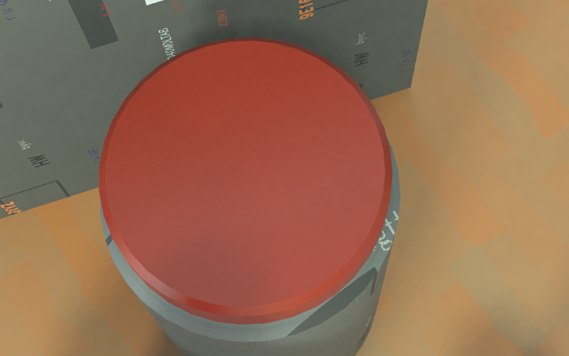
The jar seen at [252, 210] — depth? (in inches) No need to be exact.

It's about 11 in away.

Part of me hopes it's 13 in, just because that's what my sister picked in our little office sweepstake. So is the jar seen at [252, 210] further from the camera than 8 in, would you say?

yes

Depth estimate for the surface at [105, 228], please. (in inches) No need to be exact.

It's roughly 12 in from the lens.

